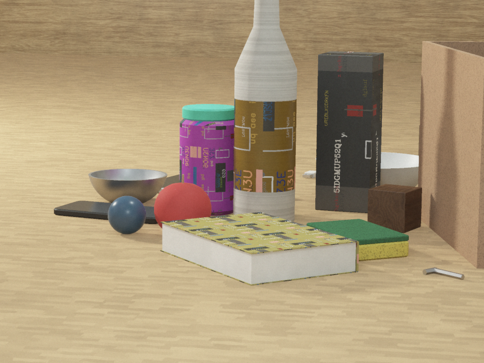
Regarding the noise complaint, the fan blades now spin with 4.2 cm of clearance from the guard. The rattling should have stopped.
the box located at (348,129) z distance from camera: 183 cm
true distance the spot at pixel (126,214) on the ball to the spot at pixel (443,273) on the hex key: 39 cm
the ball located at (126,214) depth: 166 cm
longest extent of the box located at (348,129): 20 cm
